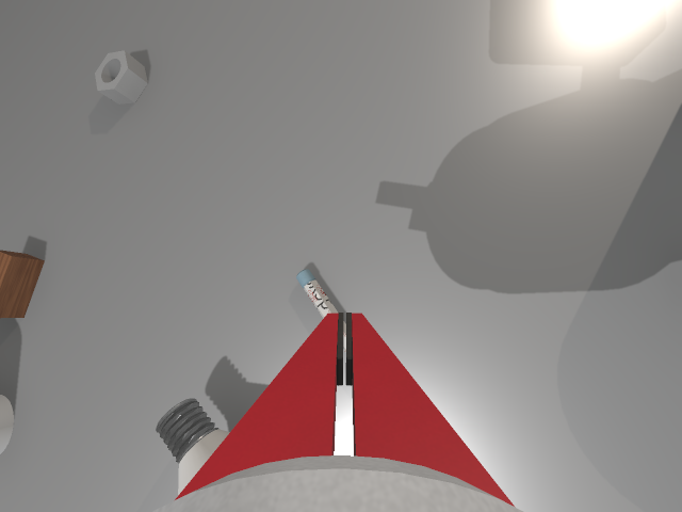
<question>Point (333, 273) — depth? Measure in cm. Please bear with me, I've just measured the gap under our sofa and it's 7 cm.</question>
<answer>20.6</answer>
